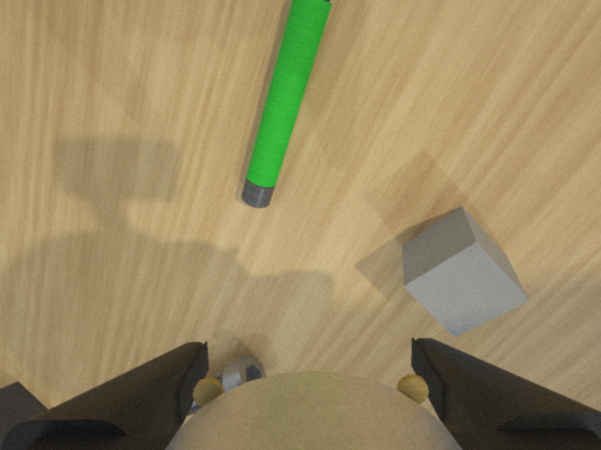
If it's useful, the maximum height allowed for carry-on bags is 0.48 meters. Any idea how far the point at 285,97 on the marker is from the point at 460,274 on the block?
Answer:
about 0.09 meters
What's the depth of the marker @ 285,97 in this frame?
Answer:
about 0.137 meters
